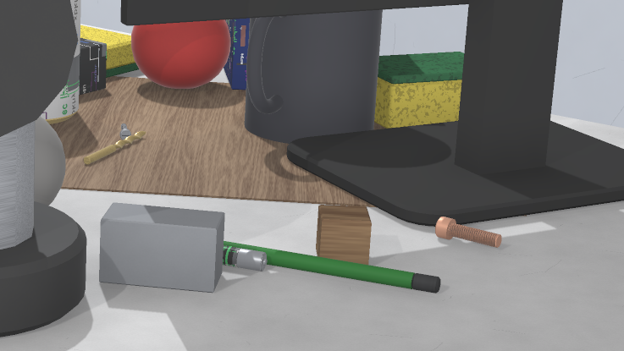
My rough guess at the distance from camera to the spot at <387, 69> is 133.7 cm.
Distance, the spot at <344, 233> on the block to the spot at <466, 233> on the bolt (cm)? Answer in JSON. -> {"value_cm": 8.8}
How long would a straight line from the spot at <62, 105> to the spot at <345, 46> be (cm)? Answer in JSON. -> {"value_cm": 20}
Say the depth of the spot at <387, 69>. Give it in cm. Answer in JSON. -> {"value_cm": 117.8}
